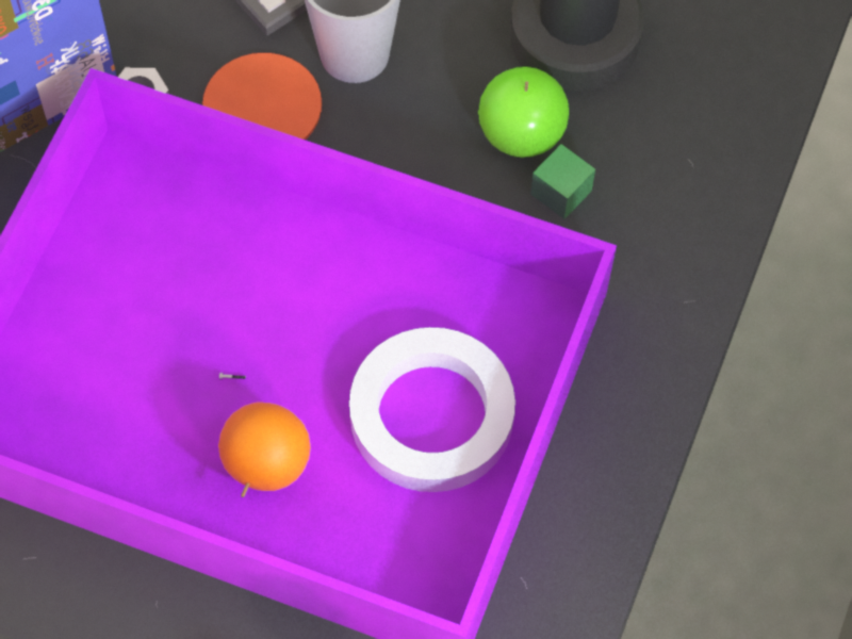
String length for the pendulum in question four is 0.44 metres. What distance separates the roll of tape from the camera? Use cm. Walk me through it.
Actual size ≈ 11.3 cm
Endpoints: (350, 410), (513, 410)
Size in the image = 513 - 350 = 163 px
Focal length ≈ 2030 px
Distance from the camera = focal length · actual size / size in the image = 2030 · 11.3 / 163 = 140.7 cm
